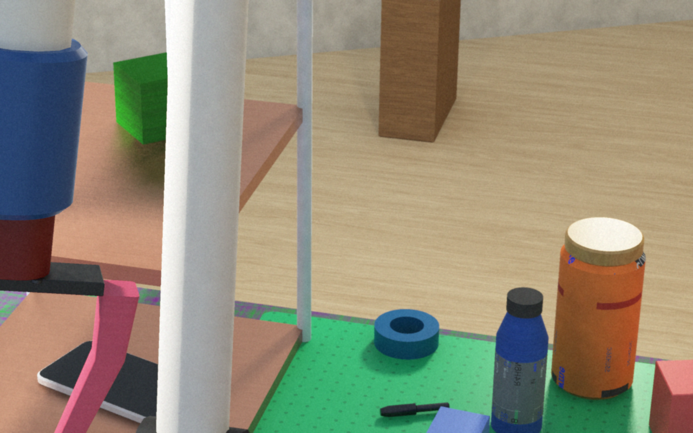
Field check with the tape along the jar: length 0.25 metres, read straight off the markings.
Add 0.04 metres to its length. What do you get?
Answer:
0.29 metres
